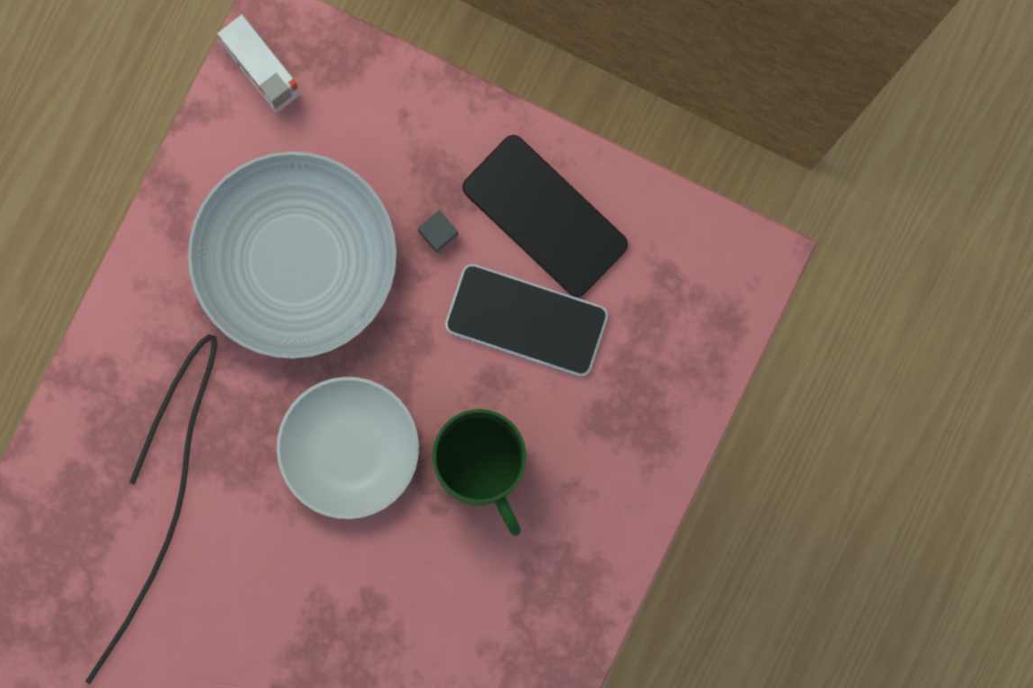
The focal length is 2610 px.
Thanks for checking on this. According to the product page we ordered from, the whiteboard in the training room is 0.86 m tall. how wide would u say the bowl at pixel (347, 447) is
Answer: Approx. 0.13 m
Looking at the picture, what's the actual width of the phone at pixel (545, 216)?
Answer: Approx. 0.07 m
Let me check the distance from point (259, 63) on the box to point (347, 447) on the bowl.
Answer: Approx. 0.36 m
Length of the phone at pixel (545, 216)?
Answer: Approx. 0.15 m
